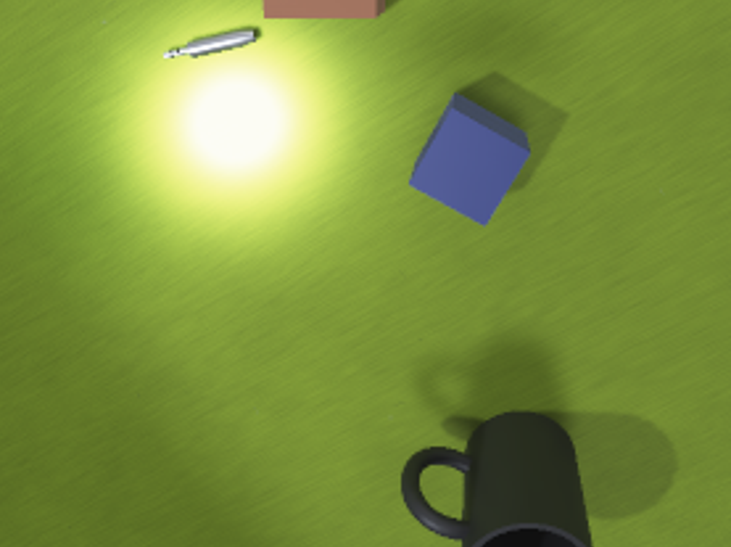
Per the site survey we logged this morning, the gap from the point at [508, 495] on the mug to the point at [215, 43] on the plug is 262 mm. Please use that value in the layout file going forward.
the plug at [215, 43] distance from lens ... 391 mm.
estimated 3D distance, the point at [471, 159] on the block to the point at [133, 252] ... 199 mm.
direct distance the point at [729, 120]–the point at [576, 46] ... 86 mm.
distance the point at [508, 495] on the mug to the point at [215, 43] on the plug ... 262 mm.
